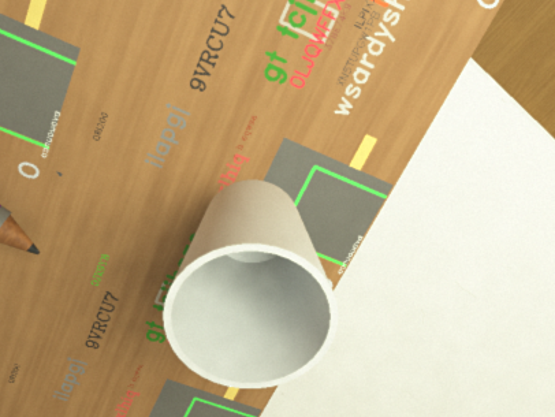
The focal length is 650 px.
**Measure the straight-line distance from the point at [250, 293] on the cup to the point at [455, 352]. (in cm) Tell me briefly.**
Looks like 13.8 cm.

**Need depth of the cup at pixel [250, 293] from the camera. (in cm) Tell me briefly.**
Somewhere near 32.1 cm.

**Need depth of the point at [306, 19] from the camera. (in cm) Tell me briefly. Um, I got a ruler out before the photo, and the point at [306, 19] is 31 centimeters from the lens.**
31 cm, going by the figure you gave.

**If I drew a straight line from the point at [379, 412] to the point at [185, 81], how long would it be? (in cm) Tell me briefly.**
I get 24.4 cm.

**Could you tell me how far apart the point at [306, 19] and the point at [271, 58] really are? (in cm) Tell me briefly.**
It comes to 2.4 cm.

